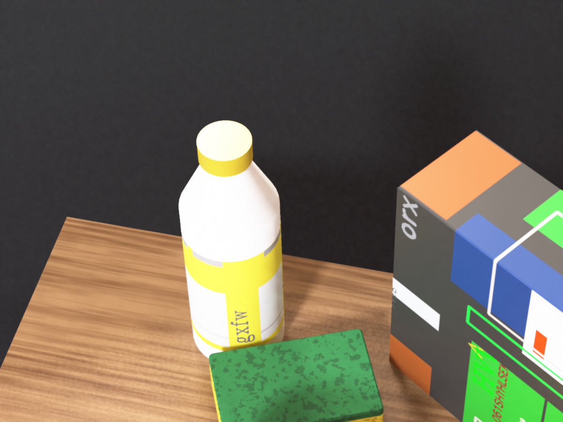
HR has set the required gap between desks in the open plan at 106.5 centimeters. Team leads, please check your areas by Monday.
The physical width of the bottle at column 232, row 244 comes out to 5.6 centimeters.
